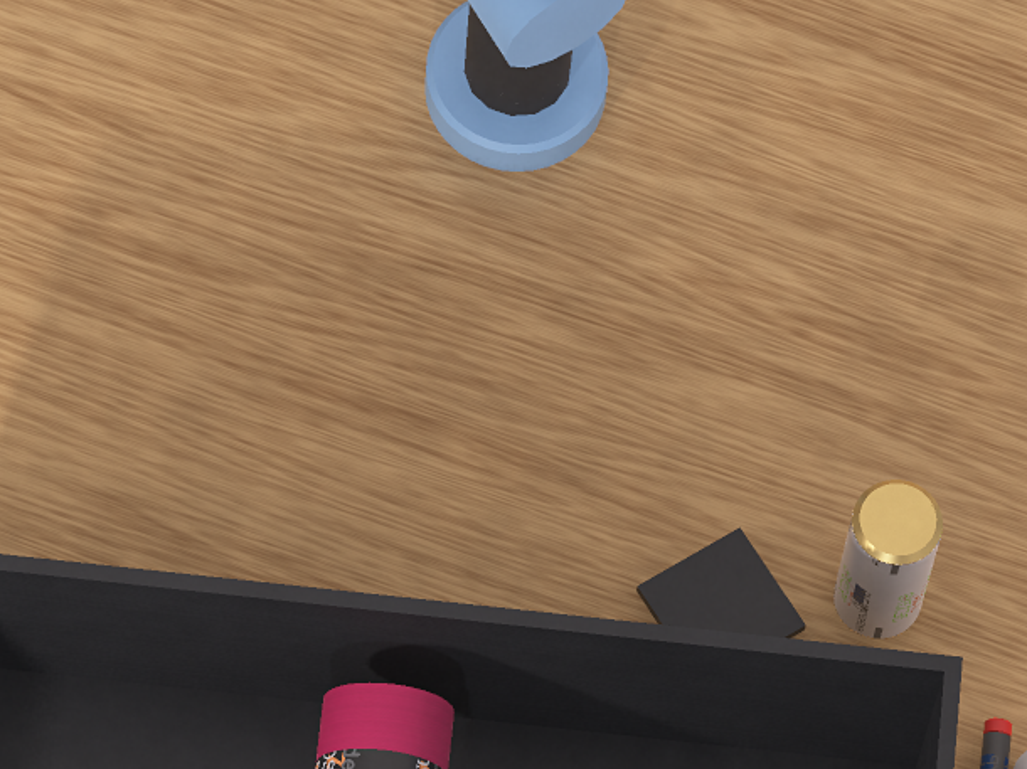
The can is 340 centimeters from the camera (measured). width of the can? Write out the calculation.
Depth = 340.0 cm (your figure)
Edges: (844, 548), (930, 570)
Span in pixels = sqrt((930 - 844)^2 + (570 - 548)^2) = 89 px
Focal length ≈ 6580 px
True span = depth * span in pixels / focal length = 340.0 * 89 / 6580 = 4.6 cm
